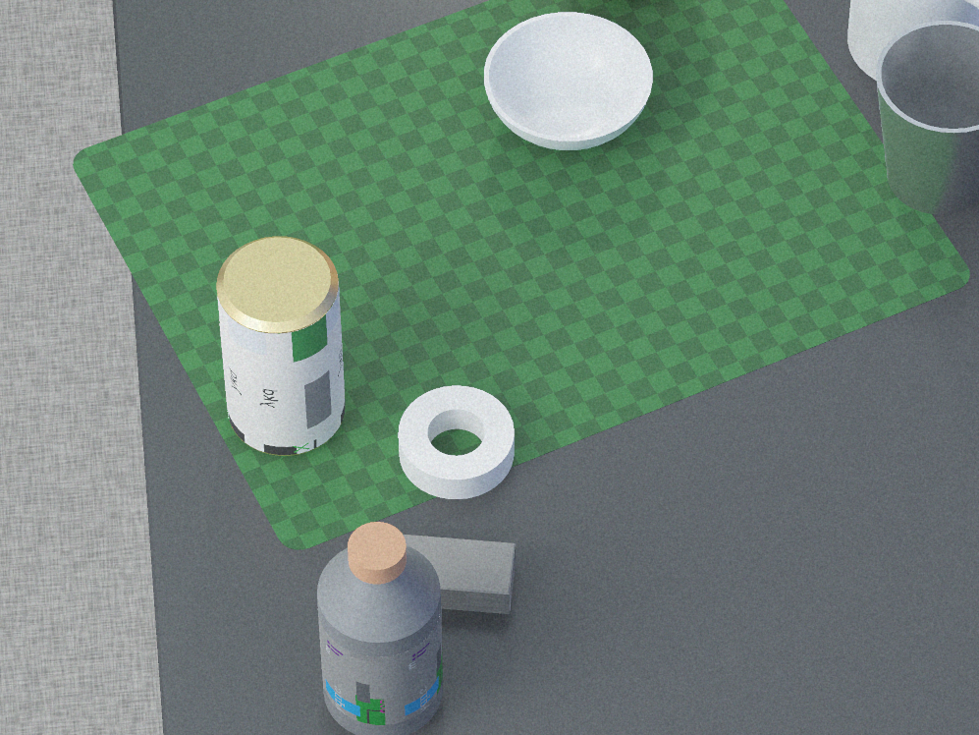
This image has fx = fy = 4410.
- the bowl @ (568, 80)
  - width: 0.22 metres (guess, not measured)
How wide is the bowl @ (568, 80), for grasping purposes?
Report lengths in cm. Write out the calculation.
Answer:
Distance ≈ 259.3 cm
Endpoints: (484, 81), (652, 81)
Apparent size = 652 − 484 = 168 px
True size = distance × apparent size ÷ focal length = 259.3 × 168 ÷ 4410 = 9.9 cm
